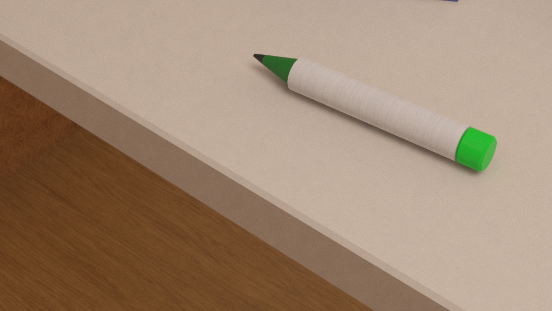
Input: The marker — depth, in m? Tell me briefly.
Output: Close to 0.383 m.
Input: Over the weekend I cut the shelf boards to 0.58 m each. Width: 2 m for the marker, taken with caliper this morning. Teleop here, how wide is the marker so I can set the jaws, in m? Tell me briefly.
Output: It looks closer to 0.015 m, so I'd double-check that 2 m.
